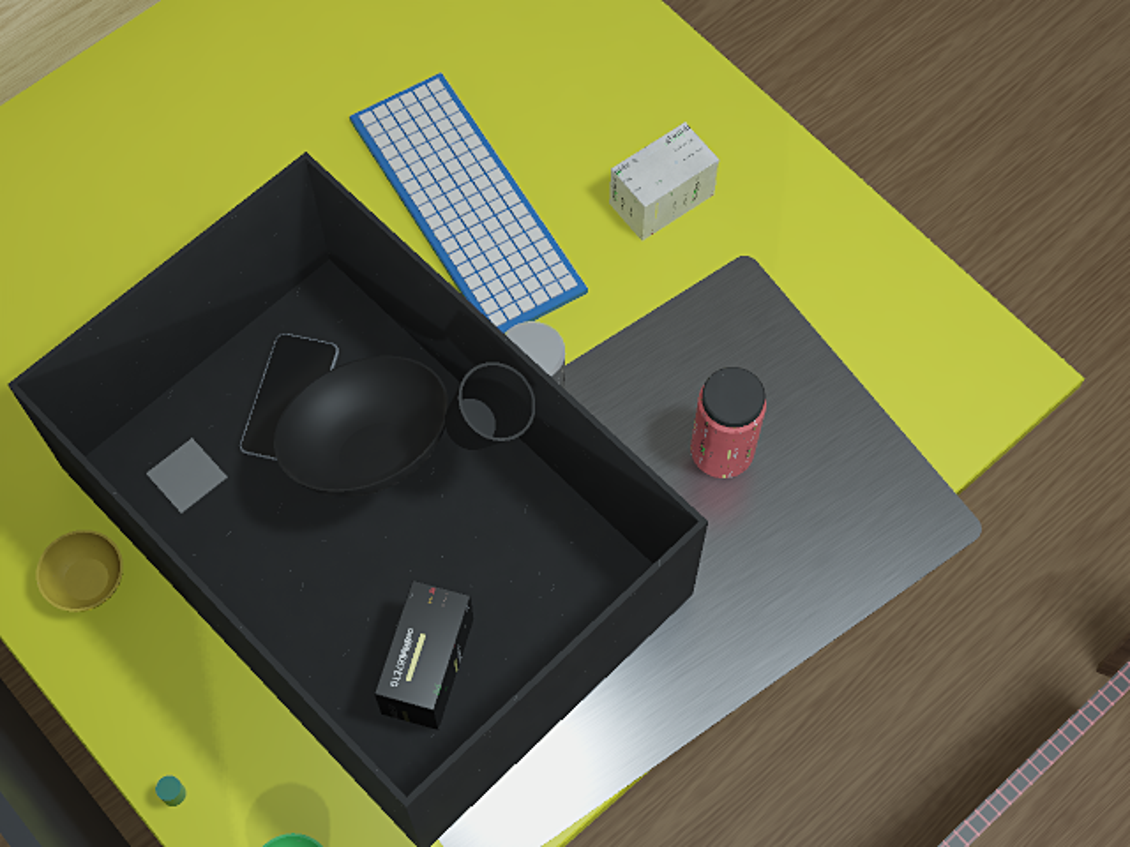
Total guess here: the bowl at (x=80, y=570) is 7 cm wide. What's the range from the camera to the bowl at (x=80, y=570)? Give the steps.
Physical span ≈ 8.8 cm
Opposite edges: (43, 552), (116, 588)
Span in the image = √((116 - 43)² + (588 - 552)²) = 81 px
Focal length ≈ 1750 px
Distance = focal length · physical span / span in the image = 1750 · 8.8 / 81 = 190.1 cm
